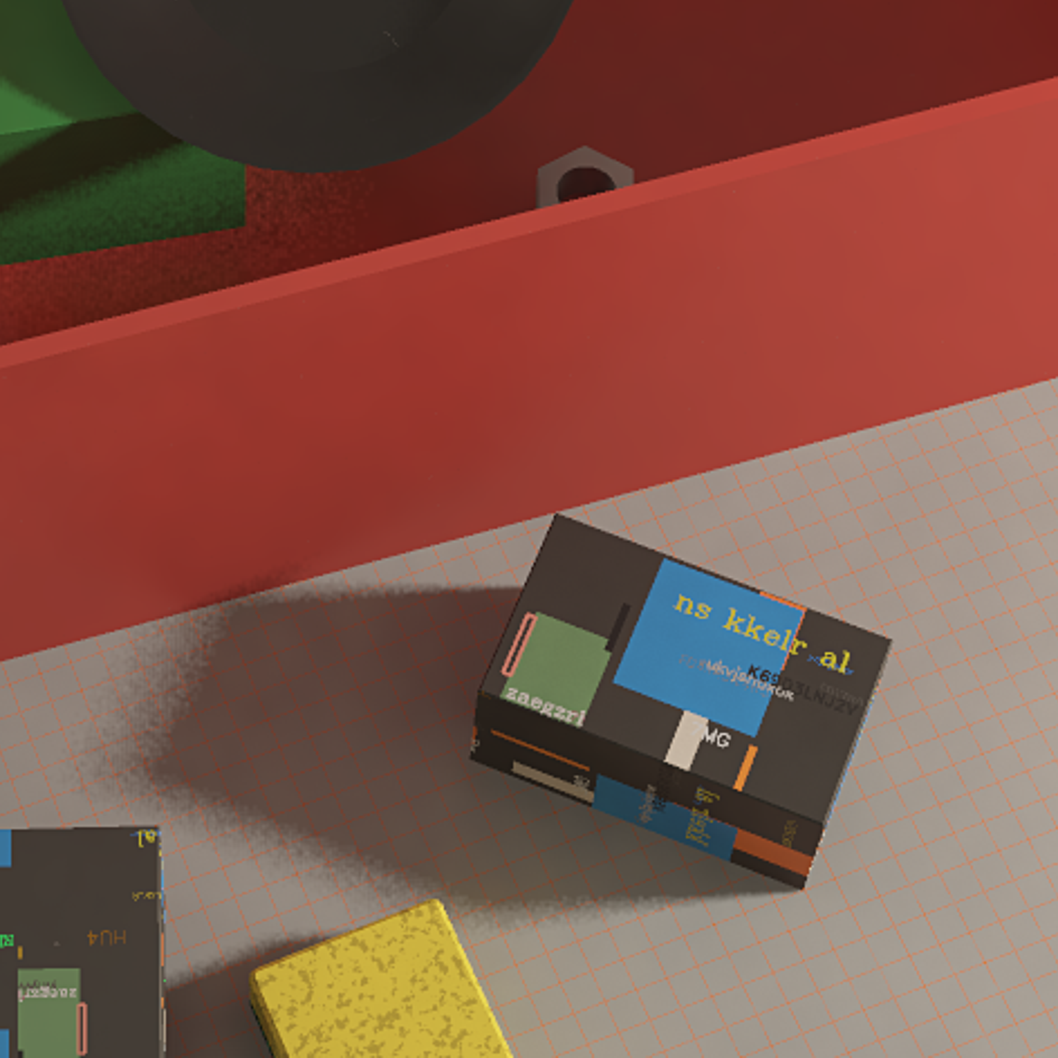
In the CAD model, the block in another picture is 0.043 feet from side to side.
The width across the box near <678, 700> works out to 0.4 feet.
